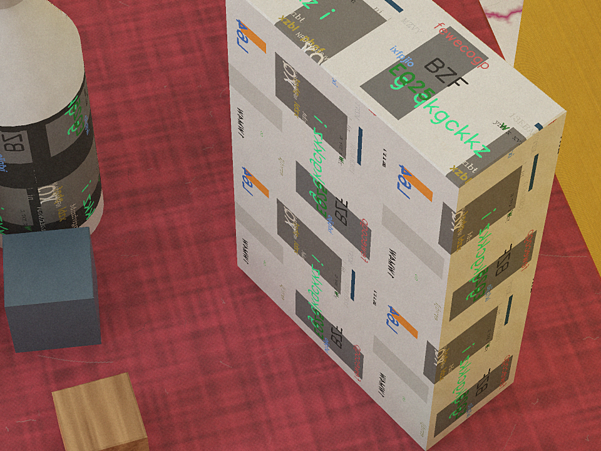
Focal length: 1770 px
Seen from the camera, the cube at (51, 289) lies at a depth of 89 centimeters.
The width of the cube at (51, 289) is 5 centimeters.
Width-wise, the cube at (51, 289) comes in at 5 centimeters.
